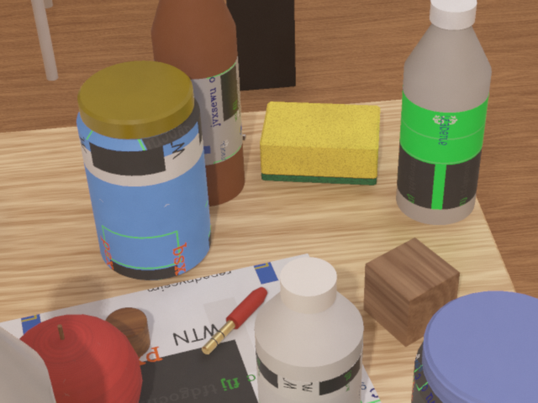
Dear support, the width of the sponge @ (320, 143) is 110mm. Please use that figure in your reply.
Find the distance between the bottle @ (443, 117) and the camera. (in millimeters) 831 millimetres
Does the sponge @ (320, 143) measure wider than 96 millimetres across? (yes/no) yes
